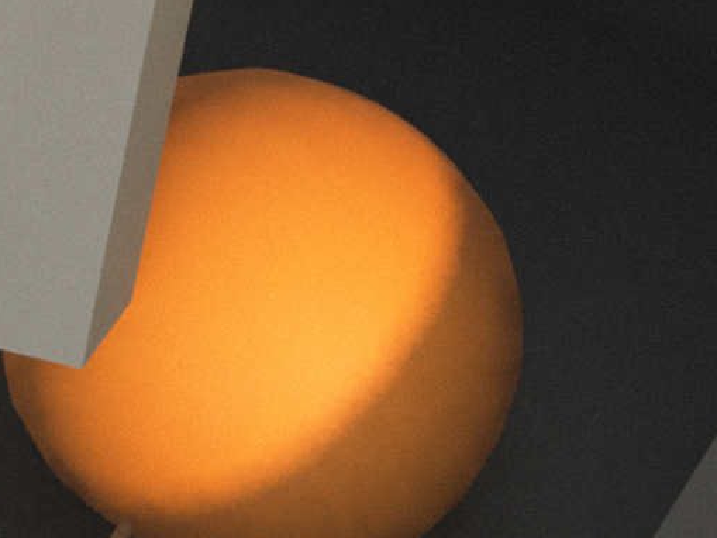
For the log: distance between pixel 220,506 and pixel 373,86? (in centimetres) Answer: around 11.4 centimetres
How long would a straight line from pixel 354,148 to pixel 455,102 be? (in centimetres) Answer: around 8.8 centimetres
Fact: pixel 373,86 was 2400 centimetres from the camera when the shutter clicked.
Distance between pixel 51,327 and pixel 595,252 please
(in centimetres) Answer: around 14.6 centimetres
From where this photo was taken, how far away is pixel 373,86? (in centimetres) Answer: About 58.3 centimetres, going by the photo. Is 2400 centimetres a typo?
